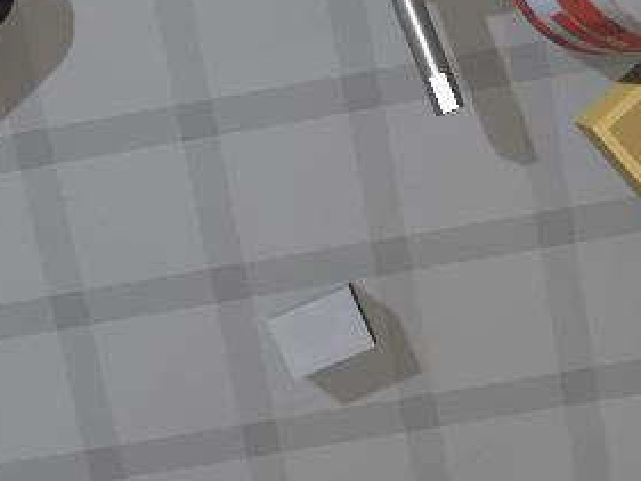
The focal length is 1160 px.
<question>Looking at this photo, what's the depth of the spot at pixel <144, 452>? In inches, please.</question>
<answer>Seen from the camera, the spot at pixel <144, 452> lies at a depth of 13.1 inches.</answer>
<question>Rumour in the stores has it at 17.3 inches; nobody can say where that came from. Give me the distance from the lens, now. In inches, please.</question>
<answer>The camera sees the spot at pixel <144, 452> at a depth of 13.1 inches.</answer>
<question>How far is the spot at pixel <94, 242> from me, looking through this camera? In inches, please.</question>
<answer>The camera is separated from the spot at pixel <94, 242> by 12.8 inches.</answer>
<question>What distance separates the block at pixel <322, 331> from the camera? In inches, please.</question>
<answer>The camera depth at the block at pixel <322, 331> is 12.3 inches.</answer>
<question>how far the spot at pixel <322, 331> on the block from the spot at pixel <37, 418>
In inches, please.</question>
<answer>Straight-line distance, the spot at pixel <322, 331> on the block to the spot at pixel <37, 418>: 3.4 inches.</answer>
